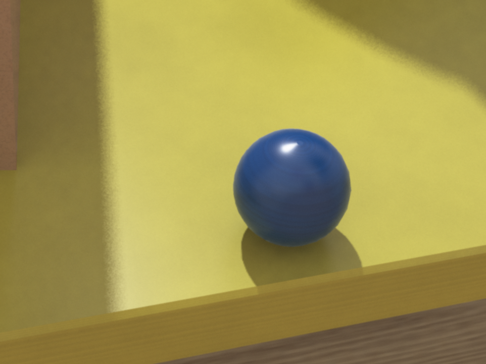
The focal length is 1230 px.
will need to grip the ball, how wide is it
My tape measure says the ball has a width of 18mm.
18mm
